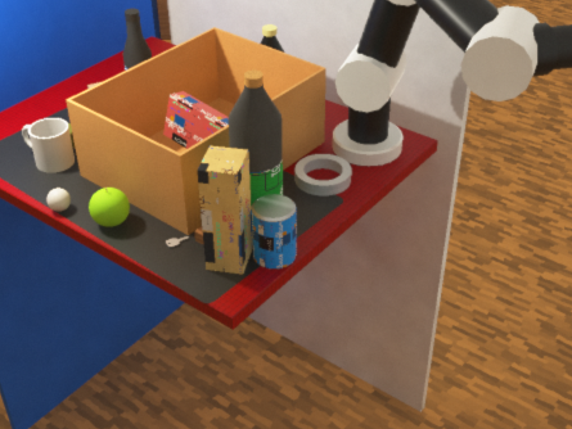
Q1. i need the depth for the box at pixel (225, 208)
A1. 133 cm

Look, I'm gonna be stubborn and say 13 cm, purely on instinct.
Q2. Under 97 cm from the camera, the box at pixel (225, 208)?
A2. No

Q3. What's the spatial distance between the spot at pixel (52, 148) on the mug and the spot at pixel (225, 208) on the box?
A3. 48 cm

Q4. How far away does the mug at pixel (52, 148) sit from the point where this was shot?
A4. 163 cm

